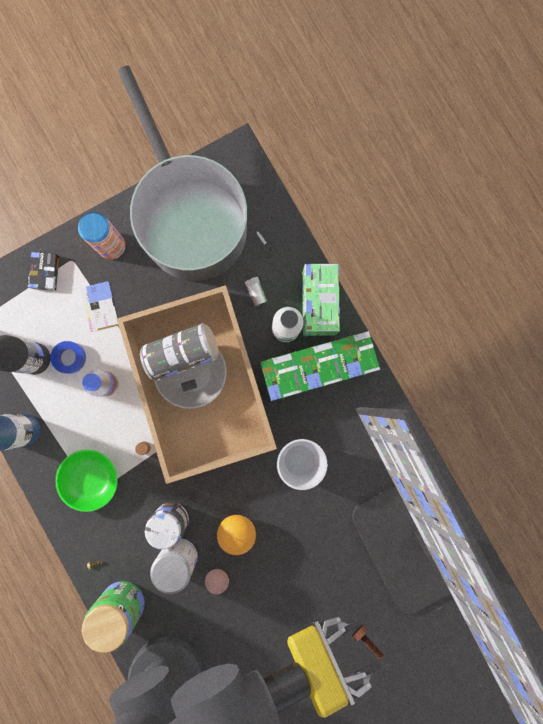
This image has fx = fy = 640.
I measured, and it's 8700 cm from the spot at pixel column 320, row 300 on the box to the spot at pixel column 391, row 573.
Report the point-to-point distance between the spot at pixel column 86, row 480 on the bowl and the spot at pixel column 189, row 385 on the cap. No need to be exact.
26 cm
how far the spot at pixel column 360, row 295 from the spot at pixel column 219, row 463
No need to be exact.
105 cm
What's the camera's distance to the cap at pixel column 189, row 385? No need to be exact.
116 cm
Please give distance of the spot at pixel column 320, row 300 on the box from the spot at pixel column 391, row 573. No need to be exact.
That 8700 cm doesn't fit this picture. I'd estimate 51 cm.
